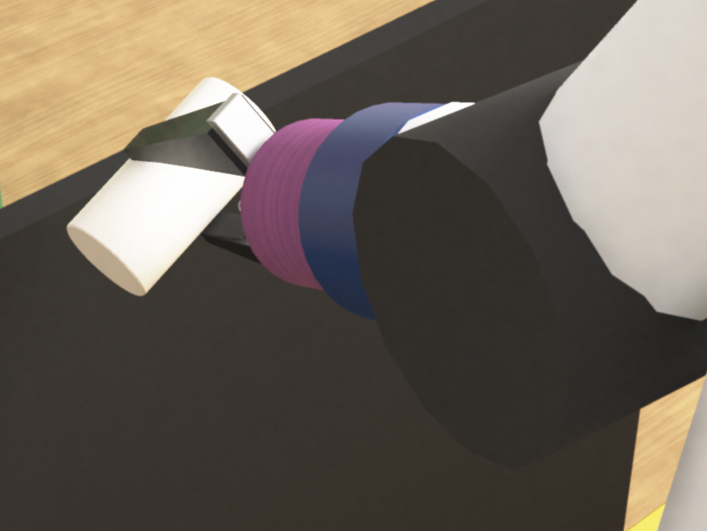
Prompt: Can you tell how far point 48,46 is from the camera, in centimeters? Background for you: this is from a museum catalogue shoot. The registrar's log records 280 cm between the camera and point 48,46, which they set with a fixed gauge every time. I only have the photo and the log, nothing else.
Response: 280 cm

